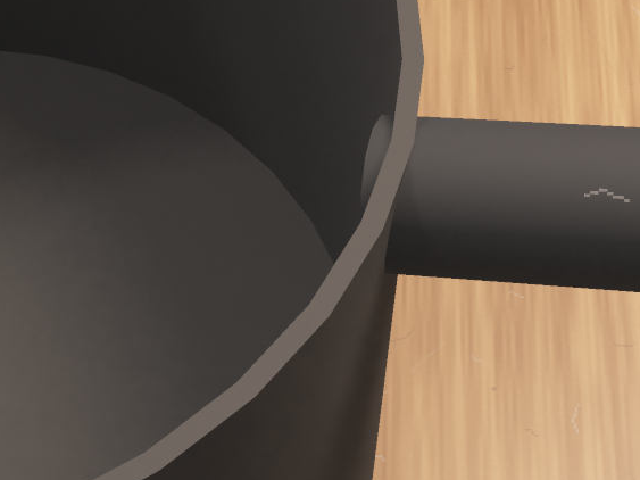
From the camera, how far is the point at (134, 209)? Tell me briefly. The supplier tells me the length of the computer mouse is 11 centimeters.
It's 36 centimeters away.
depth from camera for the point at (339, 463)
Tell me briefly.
The point at (339, 463) sits about 28 centimeters away.
